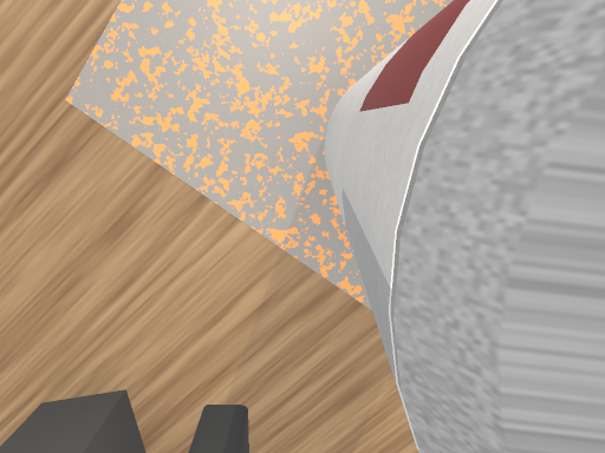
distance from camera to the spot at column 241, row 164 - 15.2 centimetres
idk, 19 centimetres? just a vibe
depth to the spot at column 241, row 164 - 15.2 centimetres
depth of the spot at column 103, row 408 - 16.3 centimetres
